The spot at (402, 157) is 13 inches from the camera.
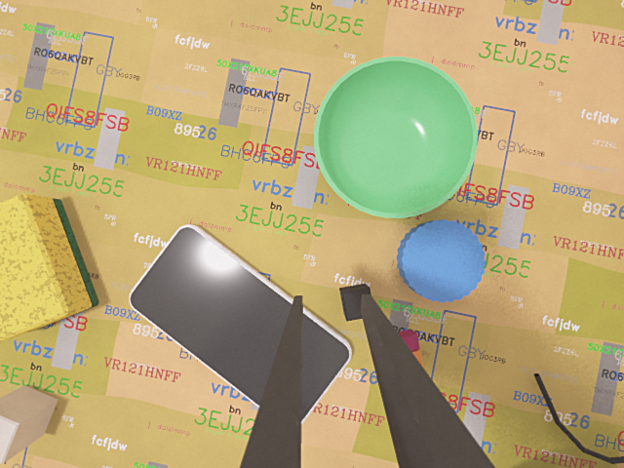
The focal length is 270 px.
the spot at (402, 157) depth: 13 inches.
